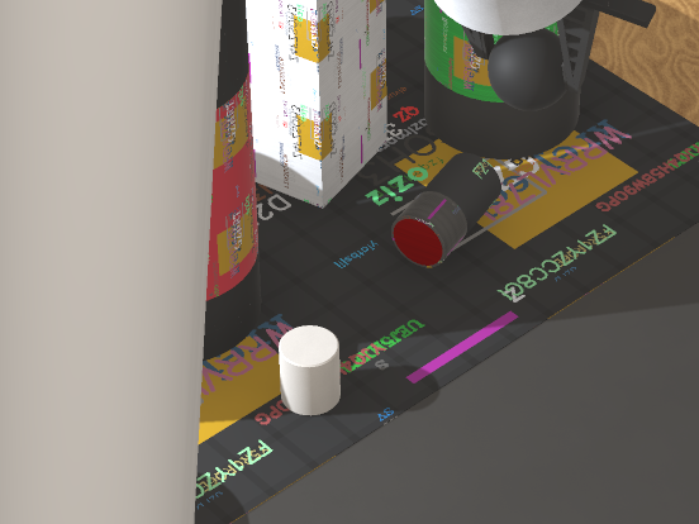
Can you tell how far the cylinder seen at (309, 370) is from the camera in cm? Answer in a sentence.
It's about 122 centimetres away.
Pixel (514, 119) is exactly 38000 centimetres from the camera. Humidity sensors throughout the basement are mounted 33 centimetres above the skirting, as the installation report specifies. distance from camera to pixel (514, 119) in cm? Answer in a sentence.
I think there's been a mix-up: it looks like 137 centimetres, not 38000 centimetres.
